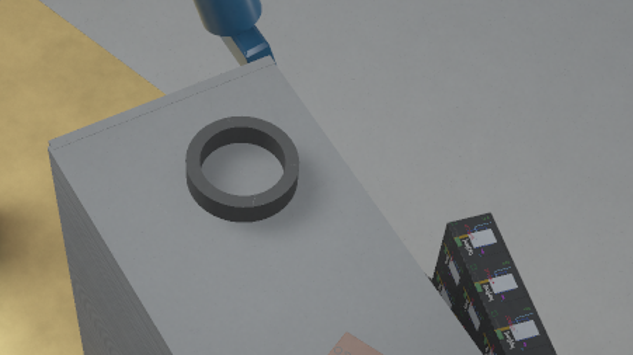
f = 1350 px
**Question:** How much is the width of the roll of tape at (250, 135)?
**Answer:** 10 cm

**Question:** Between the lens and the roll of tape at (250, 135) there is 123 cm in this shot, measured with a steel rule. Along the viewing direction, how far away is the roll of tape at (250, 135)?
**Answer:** 123 cm

